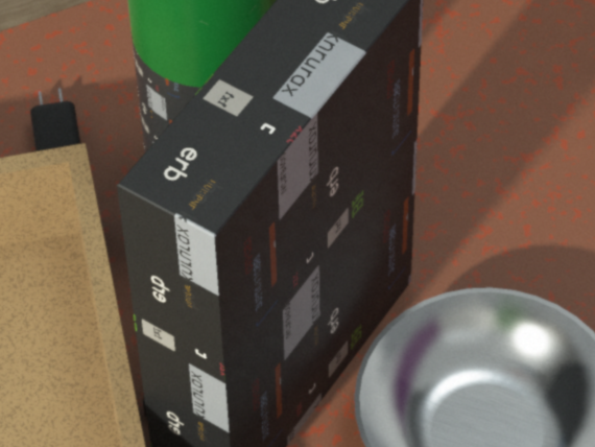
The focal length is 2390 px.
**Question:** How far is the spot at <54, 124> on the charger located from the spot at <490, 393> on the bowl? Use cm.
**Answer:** 32

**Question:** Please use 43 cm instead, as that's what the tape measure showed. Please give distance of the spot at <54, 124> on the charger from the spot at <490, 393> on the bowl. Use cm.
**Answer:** 43

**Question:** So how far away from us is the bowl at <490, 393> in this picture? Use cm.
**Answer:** 184

